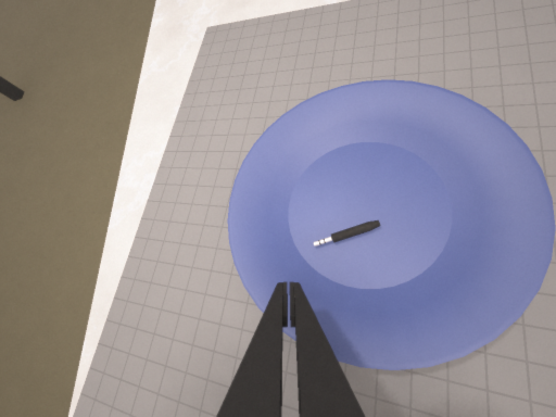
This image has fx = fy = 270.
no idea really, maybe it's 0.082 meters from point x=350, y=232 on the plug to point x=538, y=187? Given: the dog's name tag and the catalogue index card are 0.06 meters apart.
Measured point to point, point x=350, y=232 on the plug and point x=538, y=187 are 0.107 meters apart.
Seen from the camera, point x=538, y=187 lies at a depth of 0.15 meters.
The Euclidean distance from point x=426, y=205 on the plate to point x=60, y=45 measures 2.869 meters.
